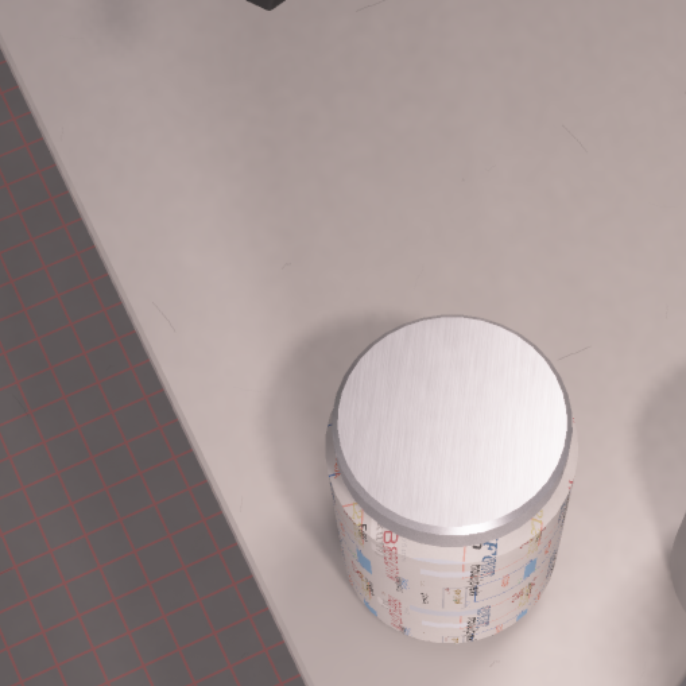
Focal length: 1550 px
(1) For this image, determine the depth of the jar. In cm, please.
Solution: 48.3 centimetres
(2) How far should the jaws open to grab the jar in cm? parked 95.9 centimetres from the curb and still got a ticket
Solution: 7.9 centimetres
